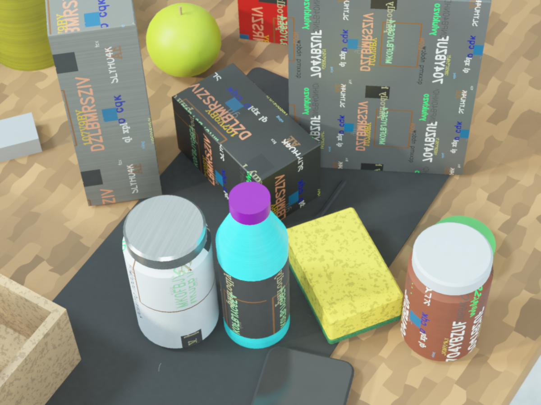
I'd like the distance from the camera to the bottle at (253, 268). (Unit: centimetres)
84.7 cm.
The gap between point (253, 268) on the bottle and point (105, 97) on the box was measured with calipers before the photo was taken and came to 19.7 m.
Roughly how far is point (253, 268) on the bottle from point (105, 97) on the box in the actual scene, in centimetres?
That 19.7 m doesn't fit this picture. I'd estimate 19.7 cm.
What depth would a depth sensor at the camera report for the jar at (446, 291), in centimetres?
84.7 cm.
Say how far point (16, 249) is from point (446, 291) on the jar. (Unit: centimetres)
38.7 cm.
